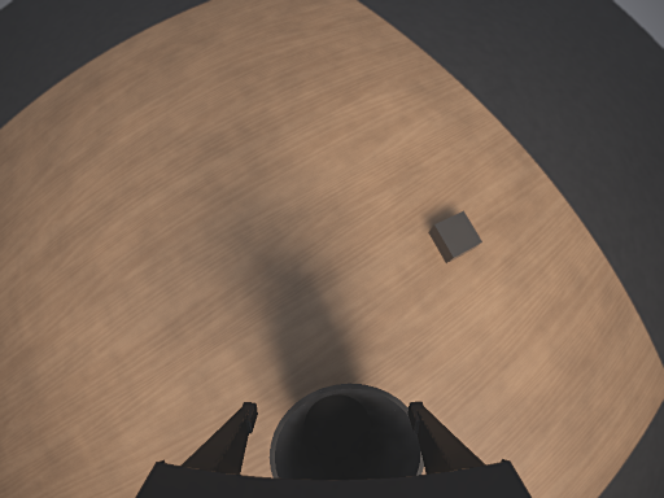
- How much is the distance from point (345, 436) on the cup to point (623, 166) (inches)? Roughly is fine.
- Estimated: 71 inches.
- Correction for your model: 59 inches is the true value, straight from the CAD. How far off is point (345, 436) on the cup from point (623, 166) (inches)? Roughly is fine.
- I'll go with the given 59 inches.
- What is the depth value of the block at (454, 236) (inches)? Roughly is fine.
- That's 10 inches.
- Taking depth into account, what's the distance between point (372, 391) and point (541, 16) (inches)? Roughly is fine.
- It comes to 85 inches.
